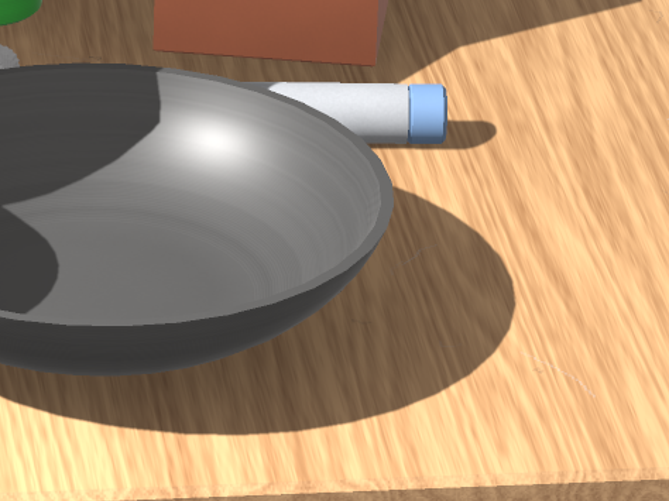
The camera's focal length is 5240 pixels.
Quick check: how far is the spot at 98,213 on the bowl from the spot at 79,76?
approximately 3.5 centimeters
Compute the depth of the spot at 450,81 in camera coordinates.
approximately 133.9 centimeters
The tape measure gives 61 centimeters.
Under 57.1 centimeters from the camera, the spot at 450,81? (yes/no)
no
